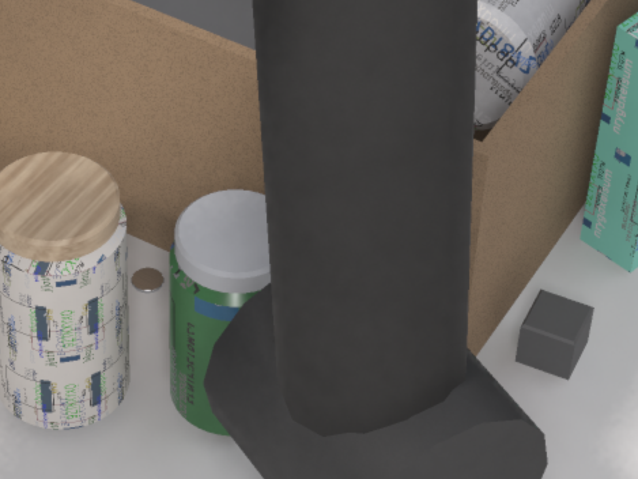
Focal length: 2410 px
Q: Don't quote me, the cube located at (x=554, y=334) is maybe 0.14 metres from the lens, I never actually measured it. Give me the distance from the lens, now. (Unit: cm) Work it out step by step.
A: Actual size ≈ 3.8 cm
Endpoints: (523, 323), (586, 345)
Size in the image = √((586 - 523)² + (345 - 323)²) = 67 px
Depth = focal length × actual size / size in the image = 2410 × 3.8 / 67 = 136.7 cm
